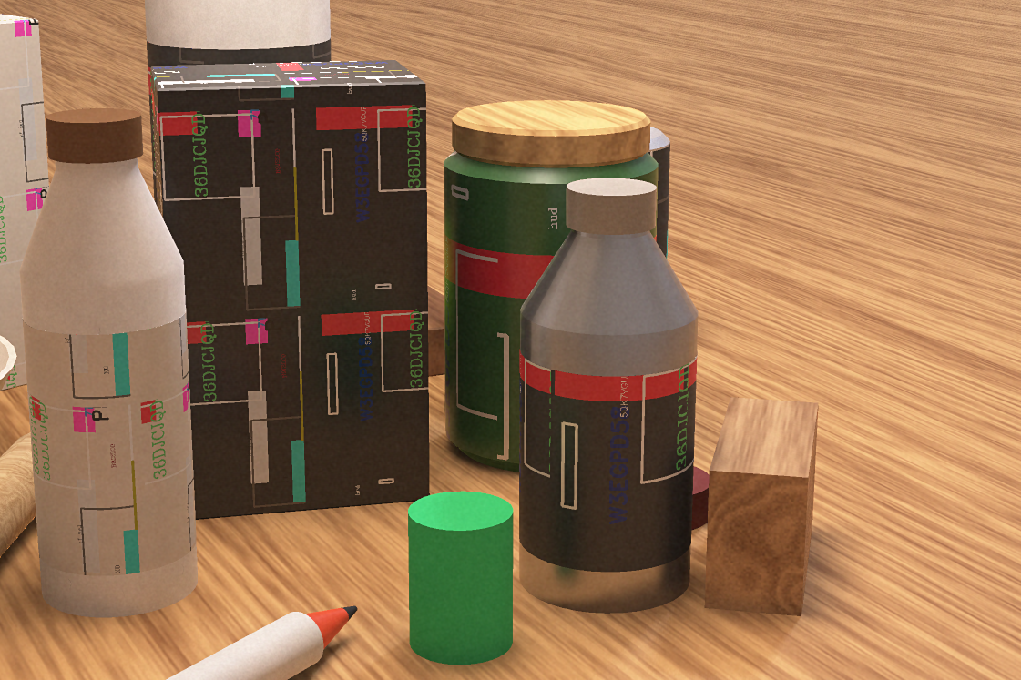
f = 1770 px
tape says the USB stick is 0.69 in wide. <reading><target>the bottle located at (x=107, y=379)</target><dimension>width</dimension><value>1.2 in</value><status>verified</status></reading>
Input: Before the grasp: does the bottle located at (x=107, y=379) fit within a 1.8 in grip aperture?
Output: yep
